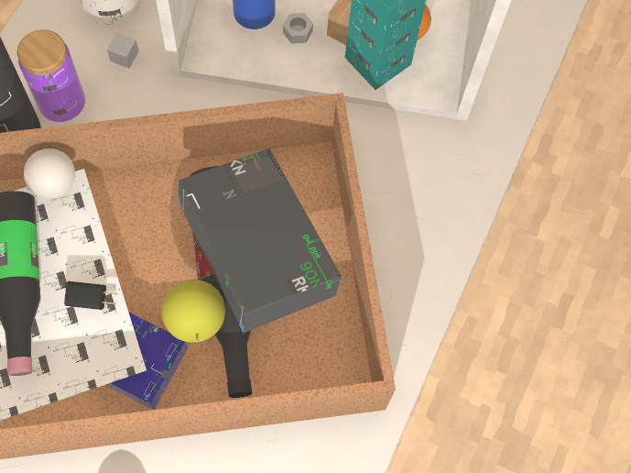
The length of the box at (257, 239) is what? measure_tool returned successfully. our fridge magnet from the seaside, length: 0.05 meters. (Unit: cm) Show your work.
Distance from the camera ~ 125.9 cm
Edge pixels: (222, 164), (295, 311)
Apparent span = sqrt((295 - 222)**2 + (311 - 164)**2) = 164 px
Focal length ~ 1010 px
Physical span = distance from the camera * apparent span / focal length = 125.9 * 164 / 1010 = 20.4 cm
